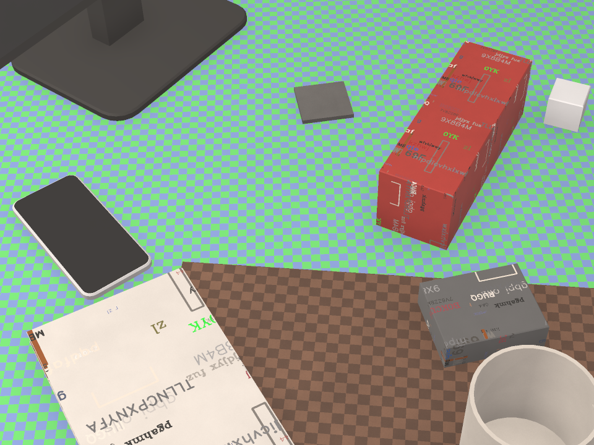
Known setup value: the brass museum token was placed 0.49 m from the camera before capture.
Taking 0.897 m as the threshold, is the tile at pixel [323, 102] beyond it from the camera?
Yep
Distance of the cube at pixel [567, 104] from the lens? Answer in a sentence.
It's about 1.032 m away.
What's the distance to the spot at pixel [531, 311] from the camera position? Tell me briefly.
Approximately 0.866 m.
